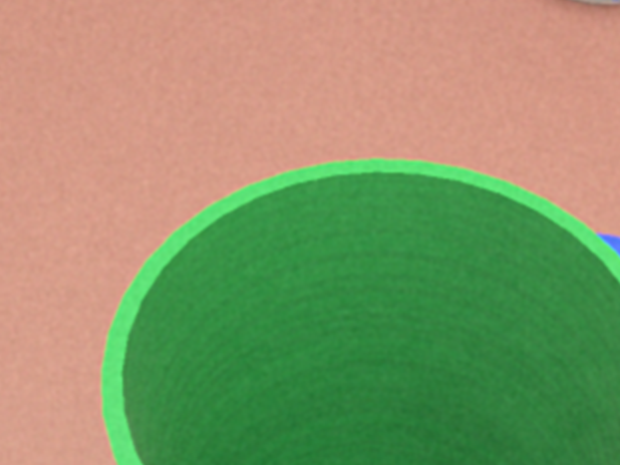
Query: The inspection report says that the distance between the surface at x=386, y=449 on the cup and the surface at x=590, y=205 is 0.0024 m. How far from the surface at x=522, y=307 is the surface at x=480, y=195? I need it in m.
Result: 0.023 m
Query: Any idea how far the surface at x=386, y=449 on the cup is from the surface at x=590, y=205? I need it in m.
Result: 0.0024 m can't be right. It looks like about 0.119 m.
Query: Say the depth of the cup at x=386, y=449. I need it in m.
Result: 0.301 m
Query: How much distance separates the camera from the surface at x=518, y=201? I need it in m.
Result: 0.251 m
